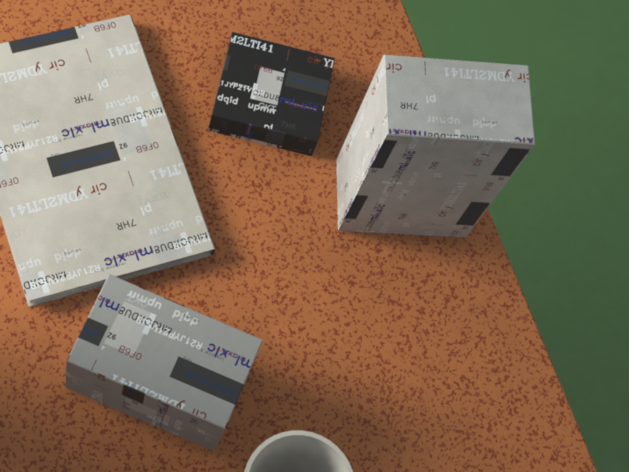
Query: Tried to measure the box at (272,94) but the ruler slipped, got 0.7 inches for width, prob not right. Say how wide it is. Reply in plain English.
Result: The width of the box at (272,94) is 3.3 inches.
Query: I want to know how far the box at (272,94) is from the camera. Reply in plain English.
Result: The box at (272,94) sits 42.2 inches from the camera.
